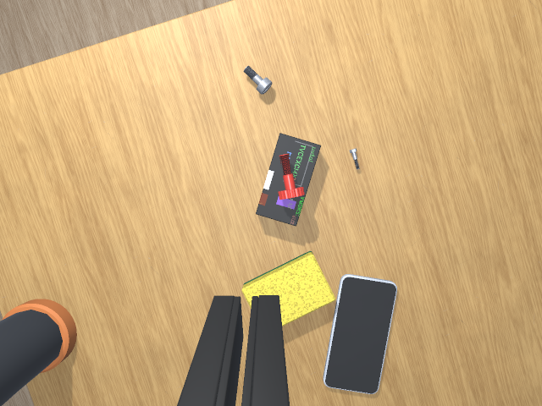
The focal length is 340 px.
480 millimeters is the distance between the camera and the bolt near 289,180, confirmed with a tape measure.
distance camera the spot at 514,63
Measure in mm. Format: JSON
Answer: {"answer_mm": 526}
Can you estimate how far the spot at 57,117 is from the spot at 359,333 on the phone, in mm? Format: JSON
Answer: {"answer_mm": 592}
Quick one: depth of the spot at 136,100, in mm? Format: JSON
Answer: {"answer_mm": 535}
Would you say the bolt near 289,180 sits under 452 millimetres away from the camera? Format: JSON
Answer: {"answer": false}
